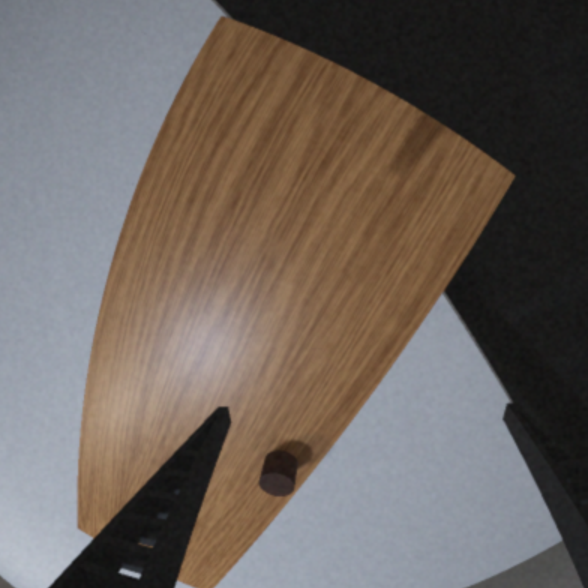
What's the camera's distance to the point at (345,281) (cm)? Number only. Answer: 25.7
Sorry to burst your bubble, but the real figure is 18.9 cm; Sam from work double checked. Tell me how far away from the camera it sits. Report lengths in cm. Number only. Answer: 18.9
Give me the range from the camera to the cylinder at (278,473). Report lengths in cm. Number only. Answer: 21.2
